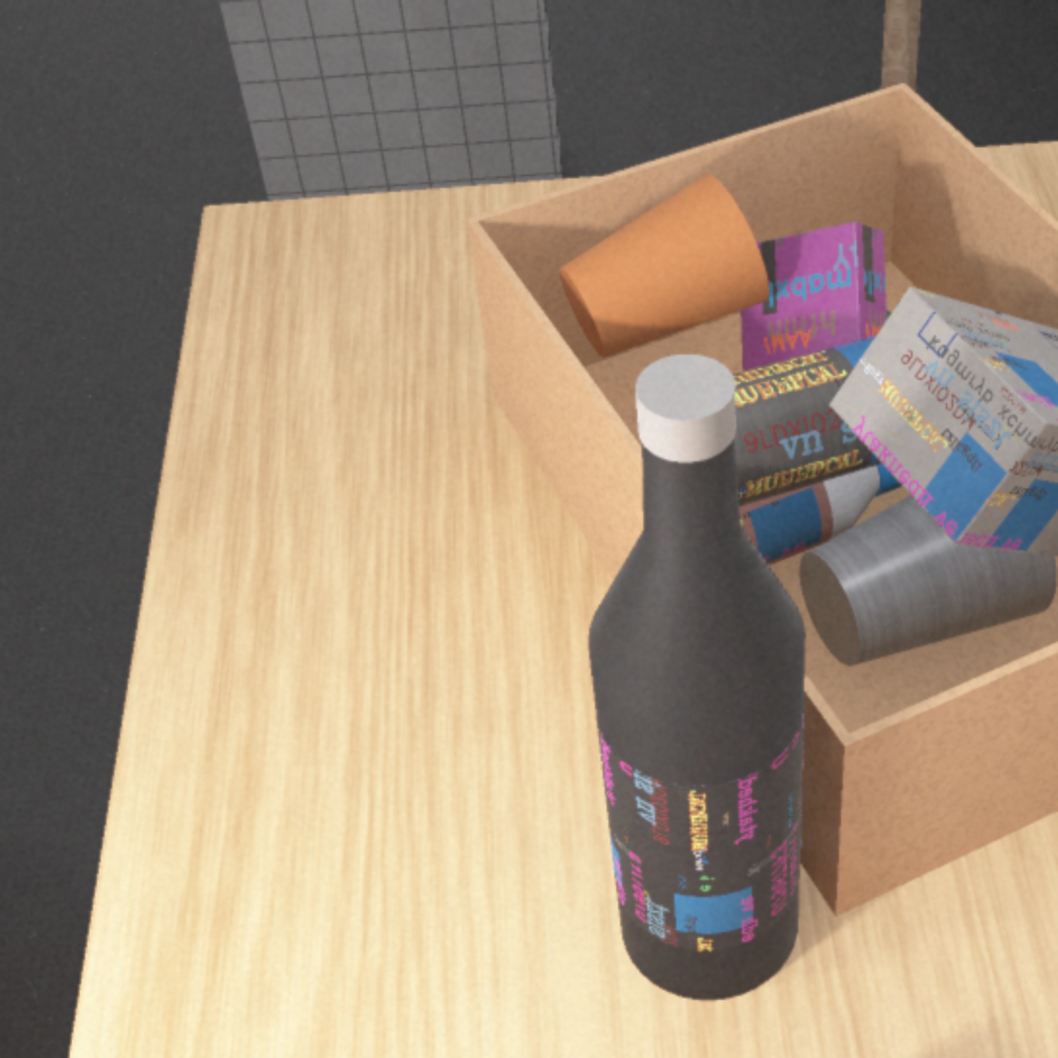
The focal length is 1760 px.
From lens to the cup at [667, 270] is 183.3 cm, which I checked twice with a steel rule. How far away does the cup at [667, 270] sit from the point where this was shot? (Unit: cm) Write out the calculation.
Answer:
Distance from the camera = 183.3 cm (as stated)
There's nothing to calculate: the depth is 183.3 cm.
